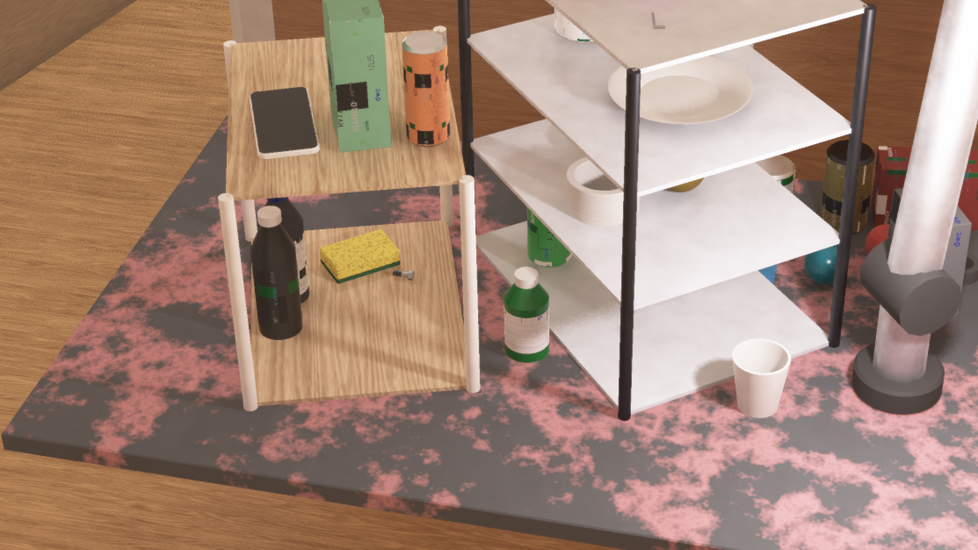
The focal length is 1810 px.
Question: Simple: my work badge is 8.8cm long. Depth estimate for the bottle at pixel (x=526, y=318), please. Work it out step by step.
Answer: Physical span ≈ 5.6 cm
Edges: (504, 314), (548, 314)
Span in the image = 548 − 504 = 44 px
Distance from the camera = focal length × physical span ÷ span in the image = 1810 × 5.6 ÷ 44 = 230.4 cm
